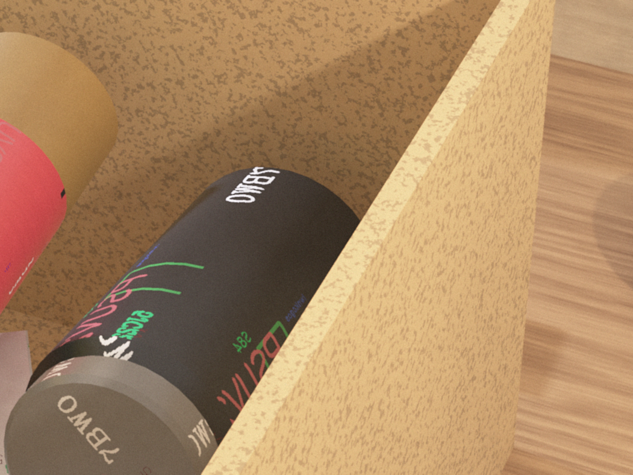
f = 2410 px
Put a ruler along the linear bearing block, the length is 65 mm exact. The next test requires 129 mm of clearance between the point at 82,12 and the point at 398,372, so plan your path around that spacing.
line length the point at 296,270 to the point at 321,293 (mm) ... 132
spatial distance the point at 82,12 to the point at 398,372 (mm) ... 212
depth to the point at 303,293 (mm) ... 767
